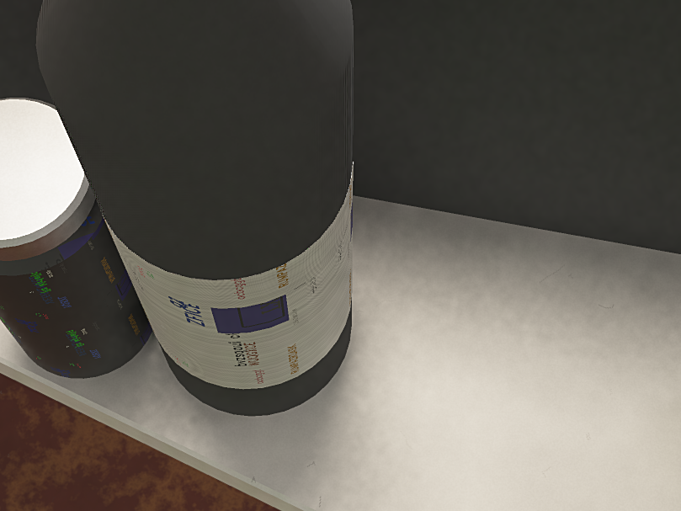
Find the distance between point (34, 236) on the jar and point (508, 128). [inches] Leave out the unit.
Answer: 7.8
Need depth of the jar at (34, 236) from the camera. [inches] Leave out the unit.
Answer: 15.6
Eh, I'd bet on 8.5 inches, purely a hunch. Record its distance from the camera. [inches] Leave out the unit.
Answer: 15.6
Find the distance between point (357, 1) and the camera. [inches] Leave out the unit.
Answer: 16.5
